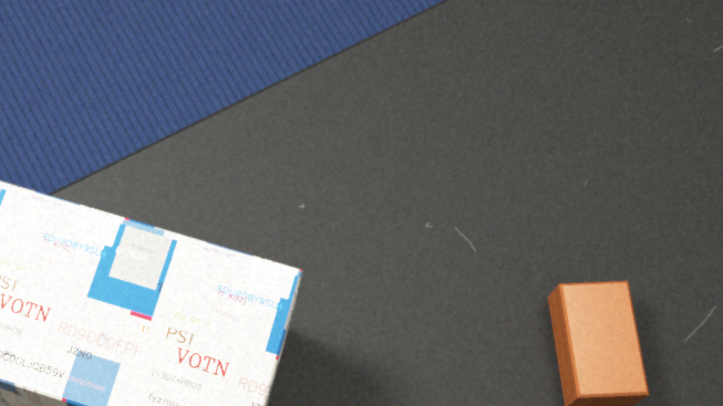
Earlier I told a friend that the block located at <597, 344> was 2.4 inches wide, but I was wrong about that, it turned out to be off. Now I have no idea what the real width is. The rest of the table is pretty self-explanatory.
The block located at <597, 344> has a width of 1.2 inches.
